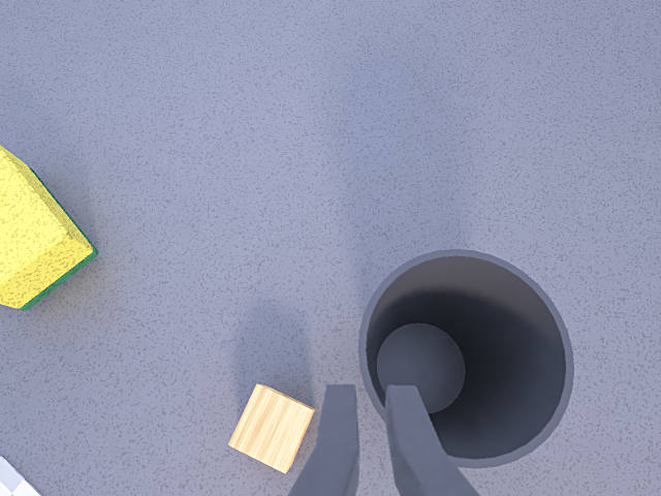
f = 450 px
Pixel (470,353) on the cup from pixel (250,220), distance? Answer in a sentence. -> The distance from pixel (470,353) on the cup to pixel (250,220) is 15.8 cm.
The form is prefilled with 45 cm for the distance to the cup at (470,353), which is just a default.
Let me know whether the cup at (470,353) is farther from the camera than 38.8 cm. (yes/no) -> no
